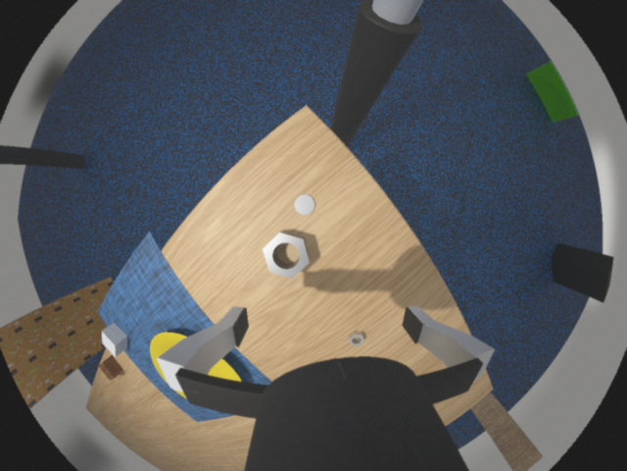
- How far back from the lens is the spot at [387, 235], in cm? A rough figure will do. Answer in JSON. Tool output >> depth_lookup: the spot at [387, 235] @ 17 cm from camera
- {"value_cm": 17}
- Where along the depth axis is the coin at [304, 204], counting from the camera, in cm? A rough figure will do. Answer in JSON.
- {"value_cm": 16}
